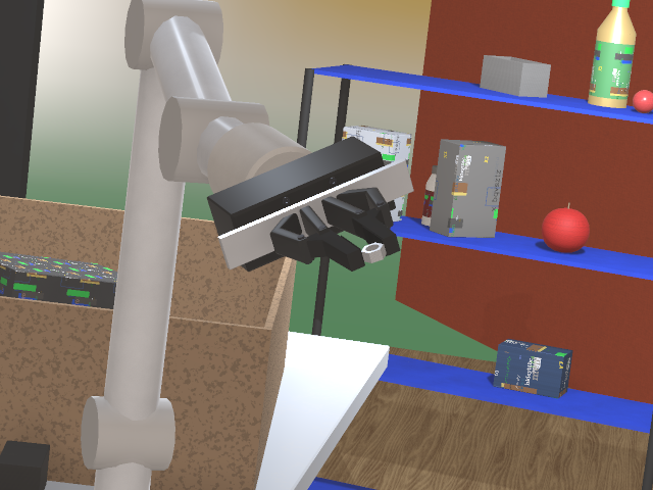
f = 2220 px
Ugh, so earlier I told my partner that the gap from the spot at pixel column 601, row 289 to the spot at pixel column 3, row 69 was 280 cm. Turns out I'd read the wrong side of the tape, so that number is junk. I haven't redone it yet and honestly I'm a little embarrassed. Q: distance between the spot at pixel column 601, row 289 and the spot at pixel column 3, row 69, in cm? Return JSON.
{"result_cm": 208}

